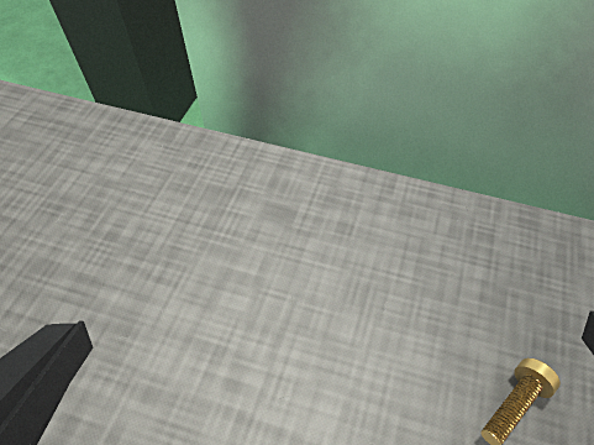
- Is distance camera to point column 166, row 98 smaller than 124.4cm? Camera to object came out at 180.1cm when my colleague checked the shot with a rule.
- no
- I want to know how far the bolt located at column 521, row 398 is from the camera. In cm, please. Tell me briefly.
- 24.7cm from the camera.
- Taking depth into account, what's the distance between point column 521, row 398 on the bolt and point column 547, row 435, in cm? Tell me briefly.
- I get 3cm.
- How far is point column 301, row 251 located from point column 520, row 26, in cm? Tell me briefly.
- I get 49.3cm.
